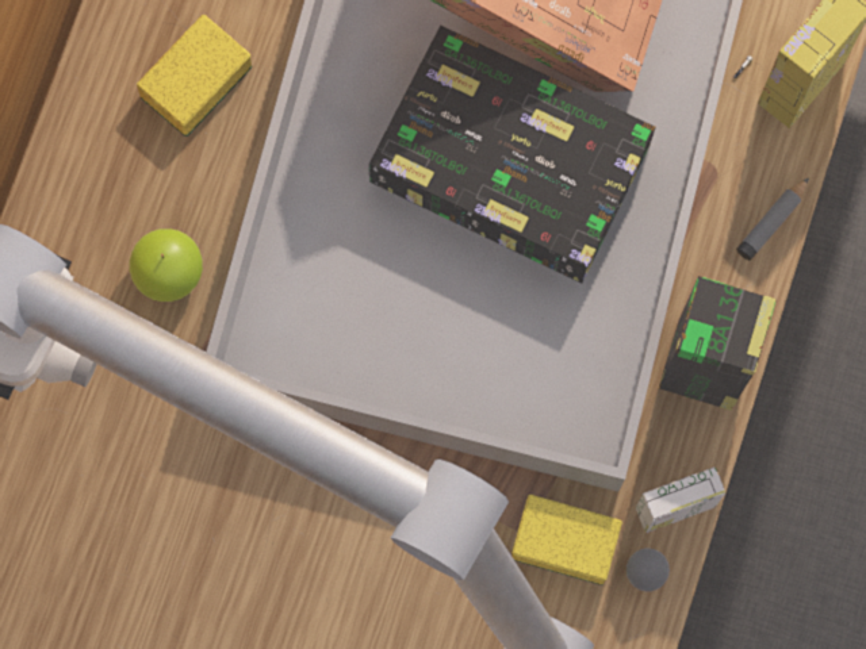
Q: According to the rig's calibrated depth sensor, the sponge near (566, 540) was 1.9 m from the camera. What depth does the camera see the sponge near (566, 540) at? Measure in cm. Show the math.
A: Depth = 190.0 cm (your figure)
So the depth is 190.0 cm.
